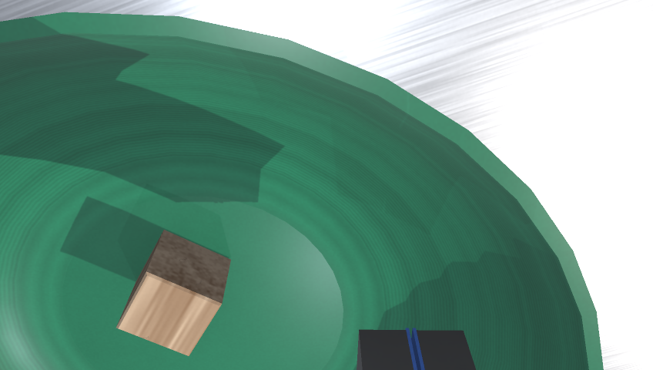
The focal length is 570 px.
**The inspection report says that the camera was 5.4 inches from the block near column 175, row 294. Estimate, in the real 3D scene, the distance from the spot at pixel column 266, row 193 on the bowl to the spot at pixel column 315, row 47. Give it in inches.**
1.5 inches

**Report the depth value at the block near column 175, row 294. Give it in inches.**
5.4 inches

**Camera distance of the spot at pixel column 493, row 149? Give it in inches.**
5.8 inches

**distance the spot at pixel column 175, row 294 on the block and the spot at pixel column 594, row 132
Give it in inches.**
4.4 inches

